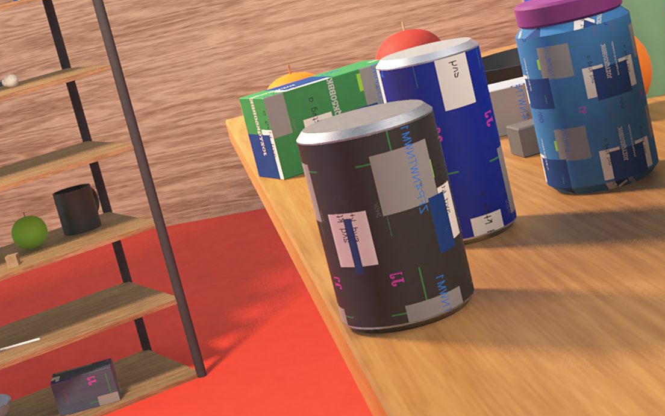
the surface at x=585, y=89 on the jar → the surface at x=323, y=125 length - 23.6 cm
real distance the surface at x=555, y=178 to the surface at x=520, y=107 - 27.2 cm
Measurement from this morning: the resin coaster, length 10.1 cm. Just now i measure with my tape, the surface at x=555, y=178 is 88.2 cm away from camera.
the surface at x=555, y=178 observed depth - 88.2 cm
